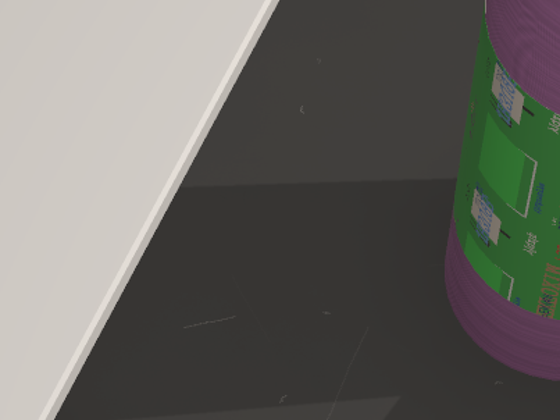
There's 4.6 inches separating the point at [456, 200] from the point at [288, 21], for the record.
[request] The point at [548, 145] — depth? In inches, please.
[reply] 28.8 inches.
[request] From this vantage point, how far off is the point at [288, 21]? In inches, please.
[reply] 35.5 inches.
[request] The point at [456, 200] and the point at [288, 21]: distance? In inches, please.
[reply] 4.6 inches.
